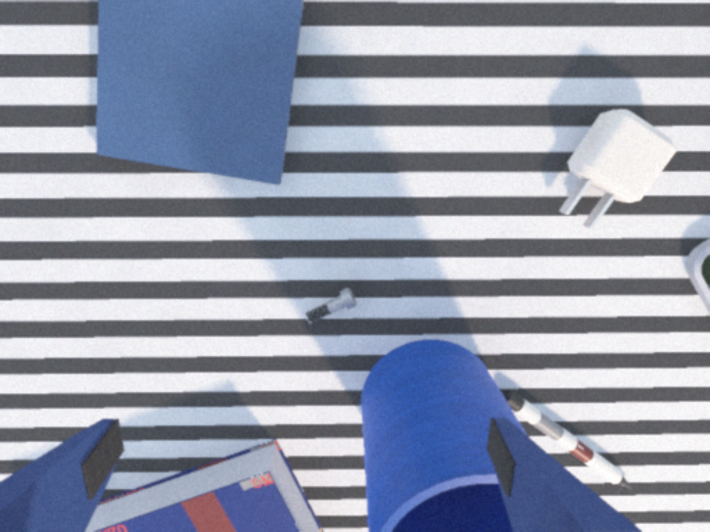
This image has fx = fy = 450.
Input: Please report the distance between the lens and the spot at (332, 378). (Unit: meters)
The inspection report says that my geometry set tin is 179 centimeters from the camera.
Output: 0.223 m.
